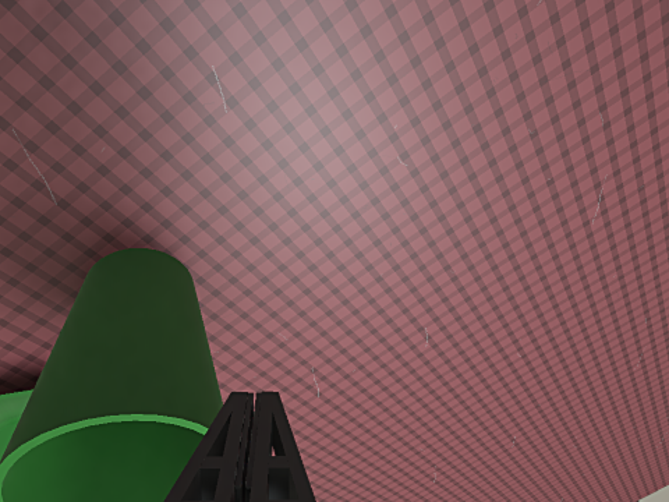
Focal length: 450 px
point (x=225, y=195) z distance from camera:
207 mm
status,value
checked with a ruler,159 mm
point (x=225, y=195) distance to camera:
159 mm
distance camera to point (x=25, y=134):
129 mm
